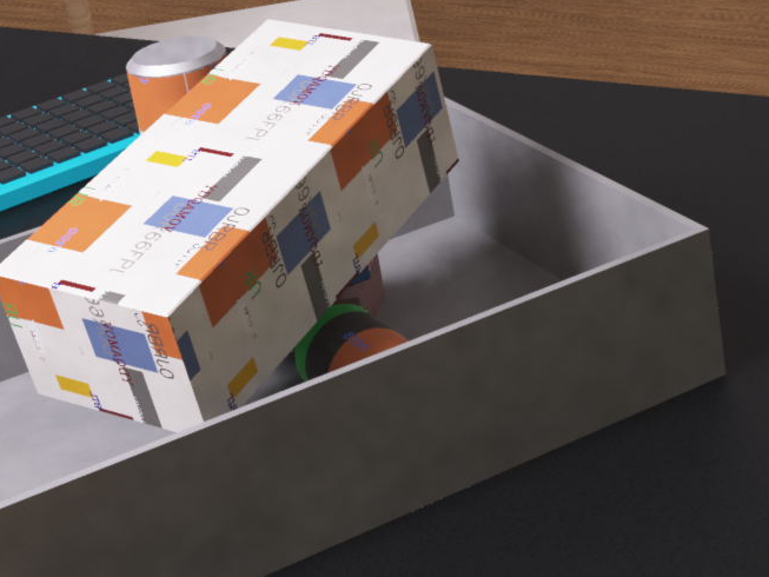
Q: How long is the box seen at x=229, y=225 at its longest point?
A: 0.232 m
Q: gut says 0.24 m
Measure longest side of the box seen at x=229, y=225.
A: 0.232 m
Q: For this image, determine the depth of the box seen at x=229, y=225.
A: 0.869 m
